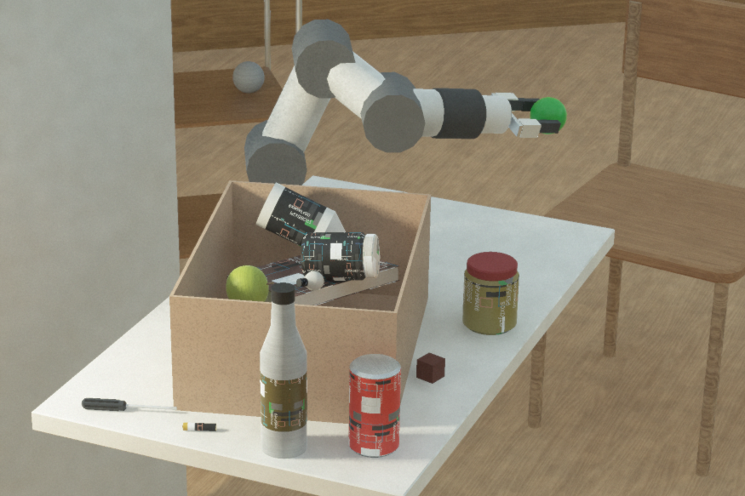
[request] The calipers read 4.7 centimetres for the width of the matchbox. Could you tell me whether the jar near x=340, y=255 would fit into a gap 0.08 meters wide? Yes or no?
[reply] yes
